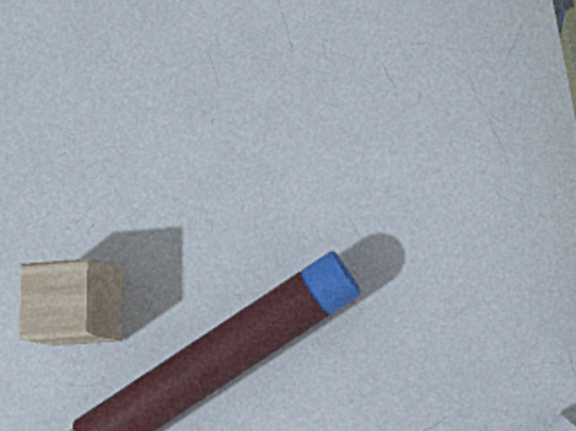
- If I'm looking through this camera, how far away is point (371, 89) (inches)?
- 11.6 in
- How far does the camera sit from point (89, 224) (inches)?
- 12.1 in
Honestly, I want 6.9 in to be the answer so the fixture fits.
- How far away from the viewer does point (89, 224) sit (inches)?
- 12.1 in
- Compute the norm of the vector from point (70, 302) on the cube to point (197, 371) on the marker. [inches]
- 1.8 in
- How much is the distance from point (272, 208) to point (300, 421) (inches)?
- 2.8 in
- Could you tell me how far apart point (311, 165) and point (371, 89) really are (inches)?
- 1.3 in
